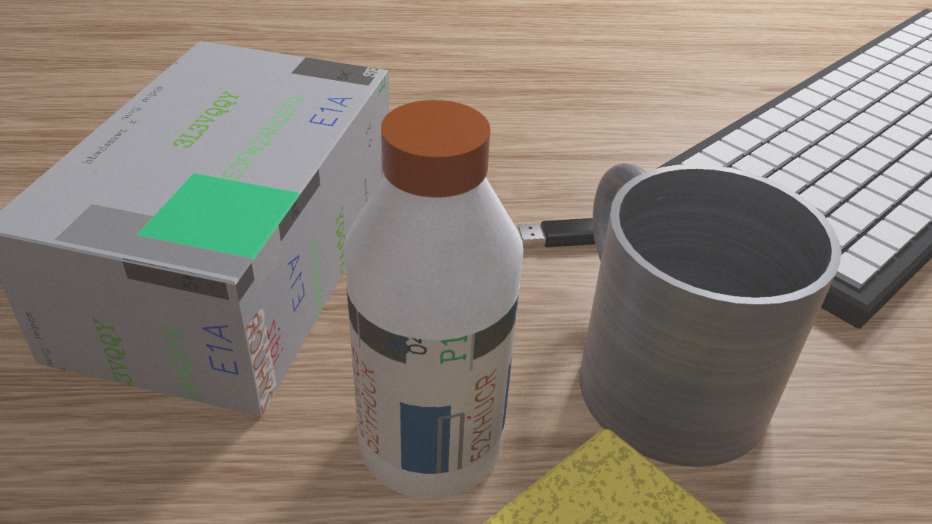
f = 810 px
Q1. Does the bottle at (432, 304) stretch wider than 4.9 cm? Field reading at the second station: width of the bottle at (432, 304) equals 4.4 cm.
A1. no

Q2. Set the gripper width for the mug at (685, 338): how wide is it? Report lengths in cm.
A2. around 6.3 cm

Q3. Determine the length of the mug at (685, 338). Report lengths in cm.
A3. around 9.5 cm

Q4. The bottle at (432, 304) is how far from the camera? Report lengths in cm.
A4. around 19.3 cm

